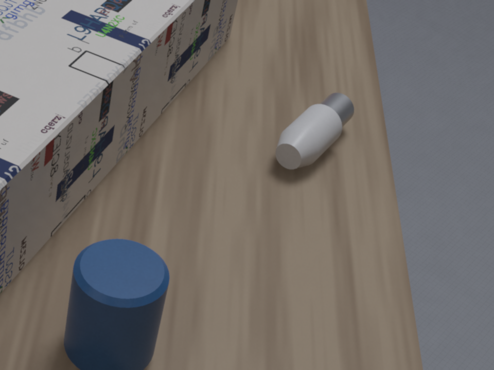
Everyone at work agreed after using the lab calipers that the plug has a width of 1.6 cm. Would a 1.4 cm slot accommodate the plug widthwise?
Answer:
No.
